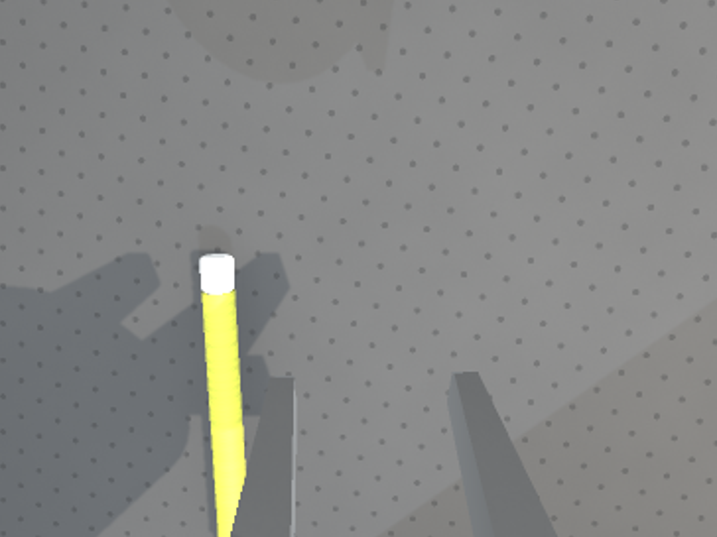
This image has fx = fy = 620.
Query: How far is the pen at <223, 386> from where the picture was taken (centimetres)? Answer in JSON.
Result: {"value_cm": 19.2}
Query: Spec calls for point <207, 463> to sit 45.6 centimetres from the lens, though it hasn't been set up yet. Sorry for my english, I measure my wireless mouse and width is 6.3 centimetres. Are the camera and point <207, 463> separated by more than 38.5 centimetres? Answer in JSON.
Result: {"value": false}
